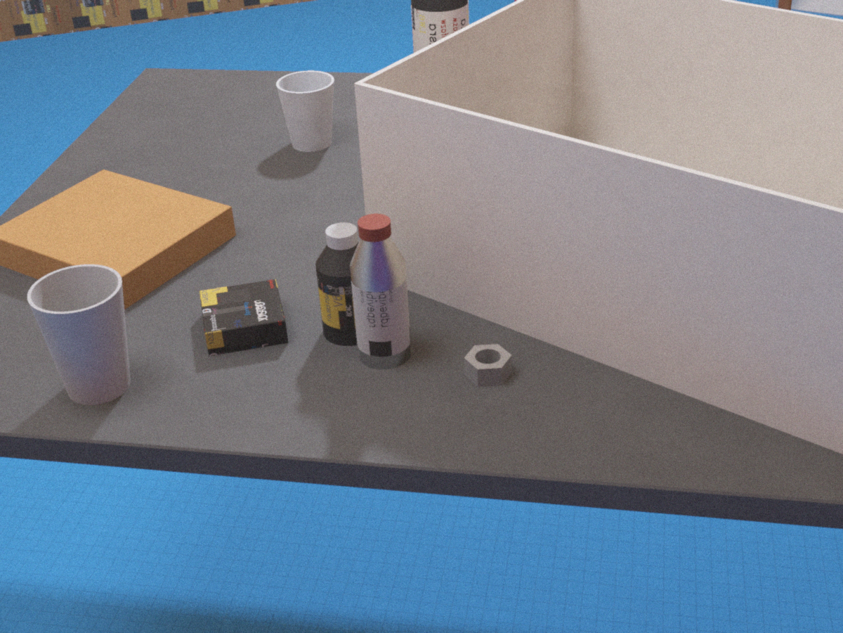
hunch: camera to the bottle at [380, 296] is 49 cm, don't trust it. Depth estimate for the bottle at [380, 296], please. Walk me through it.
Actual span ≈ 5.0 cm
Endpoints: (353, 293), (406, 289)
Span in the image = √((406 - 353)² + (293 - 289)²) = 53 px
Focal length ≈ 1170 px
Depth = focal length × actual span / span in the image = 1170 × 5.0 / 53 = 110.4 cm
